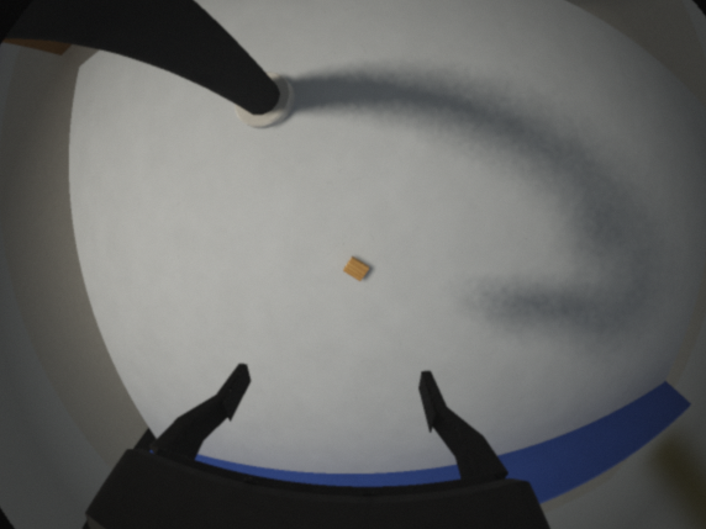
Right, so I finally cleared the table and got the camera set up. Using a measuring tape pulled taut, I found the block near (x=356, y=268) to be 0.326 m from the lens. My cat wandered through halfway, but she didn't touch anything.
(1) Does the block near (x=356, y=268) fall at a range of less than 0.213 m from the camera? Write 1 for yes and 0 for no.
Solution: 0
